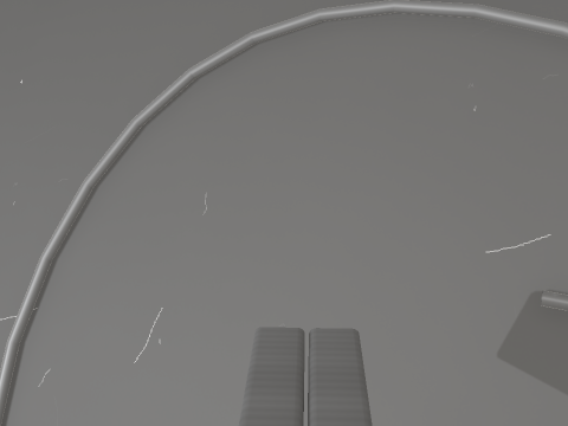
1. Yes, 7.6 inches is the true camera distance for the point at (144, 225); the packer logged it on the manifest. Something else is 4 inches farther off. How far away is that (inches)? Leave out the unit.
11.6
